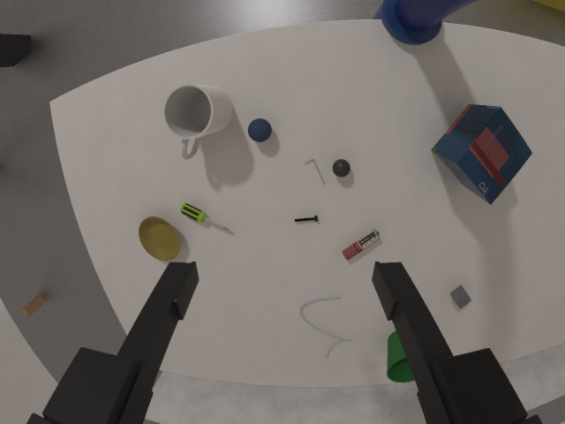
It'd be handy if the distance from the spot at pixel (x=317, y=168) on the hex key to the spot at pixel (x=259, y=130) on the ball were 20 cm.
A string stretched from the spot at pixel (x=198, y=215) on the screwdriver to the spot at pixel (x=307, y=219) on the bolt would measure 17.8 cm.
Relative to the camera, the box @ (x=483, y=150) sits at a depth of 28.4 cm.
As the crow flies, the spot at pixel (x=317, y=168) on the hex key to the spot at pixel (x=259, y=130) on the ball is 10.2 cm.
